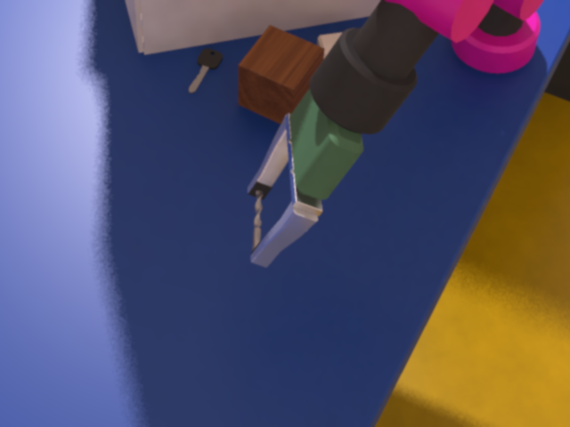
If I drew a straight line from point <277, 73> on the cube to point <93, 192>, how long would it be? 18.7 centimetres
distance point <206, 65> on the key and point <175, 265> 21.6 centimetres
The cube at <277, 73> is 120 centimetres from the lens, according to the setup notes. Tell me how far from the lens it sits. 120 centimetres
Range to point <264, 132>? 123.3 centimetres
